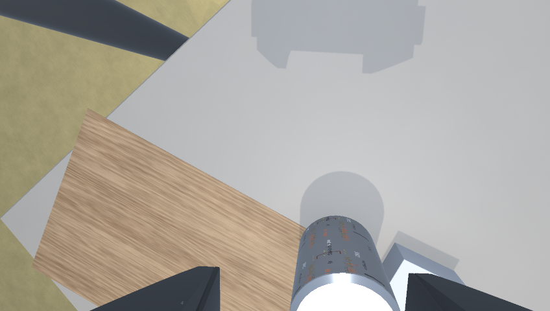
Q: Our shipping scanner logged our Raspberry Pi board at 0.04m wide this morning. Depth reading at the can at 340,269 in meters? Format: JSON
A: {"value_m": 0.197}
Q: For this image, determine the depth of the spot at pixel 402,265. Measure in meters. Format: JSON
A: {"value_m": 0.261}
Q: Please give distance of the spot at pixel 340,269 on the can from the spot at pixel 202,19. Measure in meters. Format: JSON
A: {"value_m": 1.071}
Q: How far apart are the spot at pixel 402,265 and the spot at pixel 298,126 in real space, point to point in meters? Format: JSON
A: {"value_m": 0.154}
